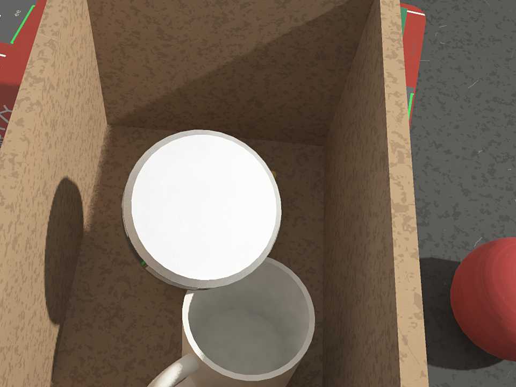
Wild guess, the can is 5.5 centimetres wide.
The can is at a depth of 33.5 centimetres.
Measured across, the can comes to 8.5 centimetres.
